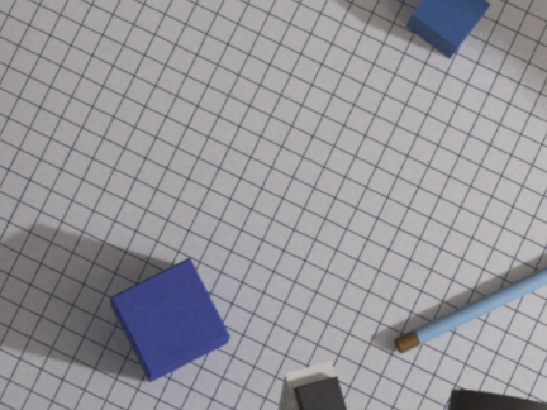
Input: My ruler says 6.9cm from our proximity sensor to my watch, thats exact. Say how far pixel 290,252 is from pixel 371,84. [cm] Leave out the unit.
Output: 11.3
